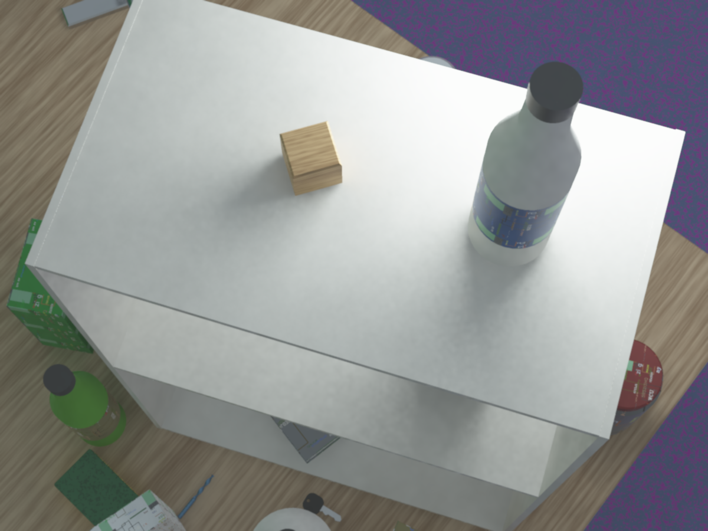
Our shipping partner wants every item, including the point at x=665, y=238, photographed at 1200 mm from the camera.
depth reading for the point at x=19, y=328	1542 mm
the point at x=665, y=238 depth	1576 mm
